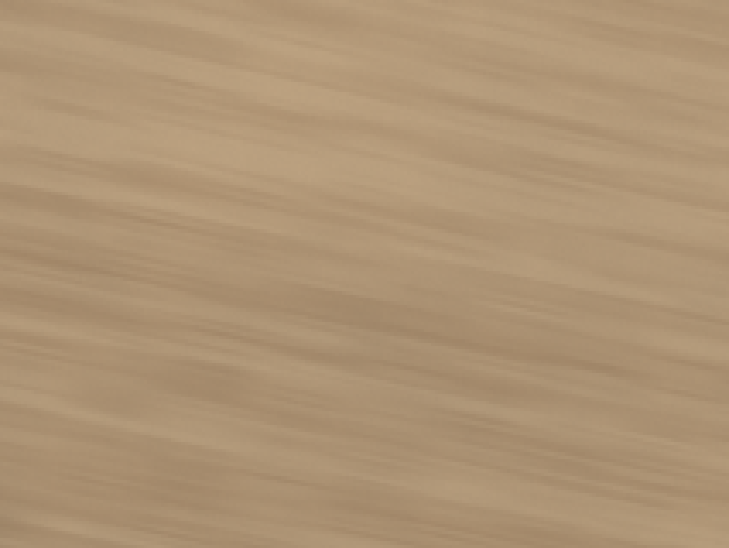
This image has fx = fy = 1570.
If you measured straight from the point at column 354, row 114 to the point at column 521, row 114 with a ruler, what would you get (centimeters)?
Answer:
They're about 3 cm apart.
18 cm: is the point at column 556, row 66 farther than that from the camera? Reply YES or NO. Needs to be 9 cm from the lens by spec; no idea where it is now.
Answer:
YES
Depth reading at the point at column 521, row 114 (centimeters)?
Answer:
Close to 33 cm.
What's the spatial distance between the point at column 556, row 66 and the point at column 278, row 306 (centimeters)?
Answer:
Looks like 8 cm.
